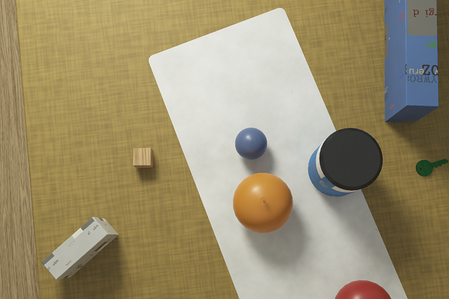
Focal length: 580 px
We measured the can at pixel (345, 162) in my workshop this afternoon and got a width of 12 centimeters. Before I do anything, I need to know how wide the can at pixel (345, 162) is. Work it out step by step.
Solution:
True span ≈ 12.0 cm, as given
There's nothing to calculate: the width is 12.0 cm.
